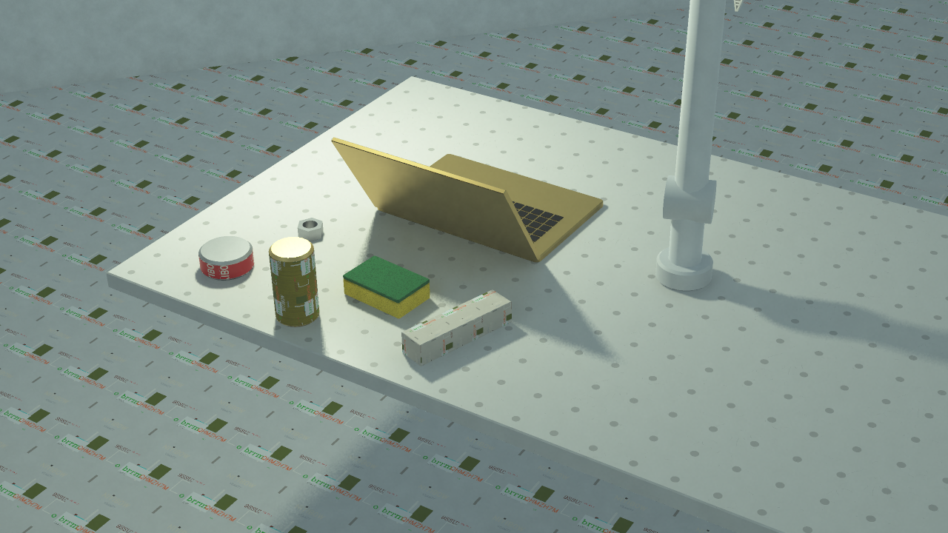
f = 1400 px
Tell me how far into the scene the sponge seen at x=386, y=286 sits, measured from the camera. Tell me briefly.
Somewhere near 6.9ft.

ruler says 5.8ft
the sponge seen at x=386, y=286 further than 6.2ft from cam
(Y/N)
N.

